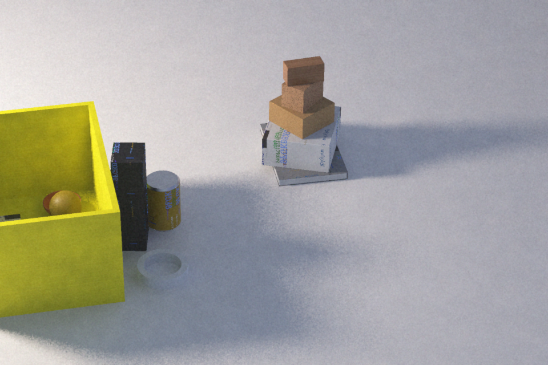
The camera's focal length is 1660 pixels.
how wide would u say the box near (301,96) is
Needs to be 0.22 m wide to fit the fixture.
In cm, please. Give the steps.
Depth ≈ 356.4 cm
Opposite edges: (302, 84), (303, 113)
Span in the image = sqrt((303 - 302)^2 + (113 - 84)^2) = 29 px
Physical span = depth * span in the image / focal length = 356.4 * 29 / 1660 = 6.2 cm
